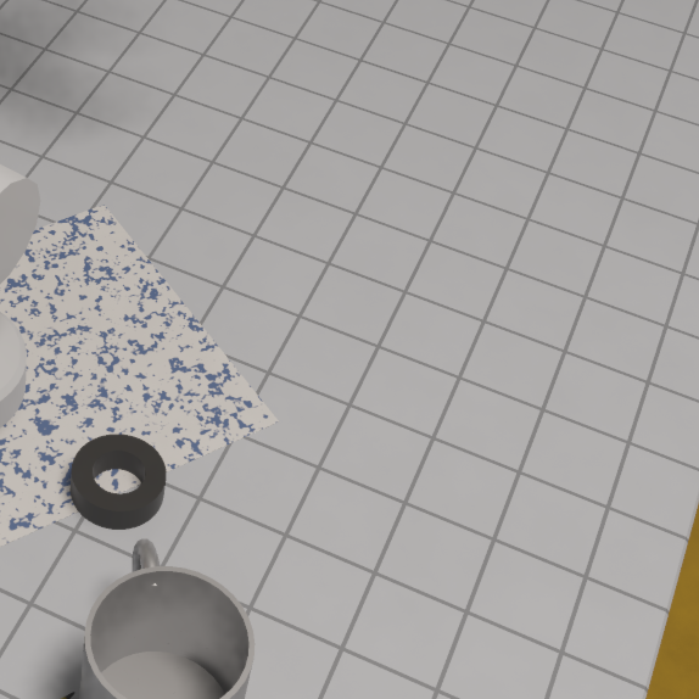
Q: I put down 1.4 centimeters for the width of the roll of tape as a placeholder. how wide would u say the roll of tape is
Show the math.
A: Depth ≈ 96.9 cm
Endpoints: (71, 481), (165, 481)
Size in pixels = 165 - 71 = 94 px
Focal length ≈ 1610 px
Real size = depth * size in pixels / focal length = 96.9 * 94 / 1610 = 5.7 cm
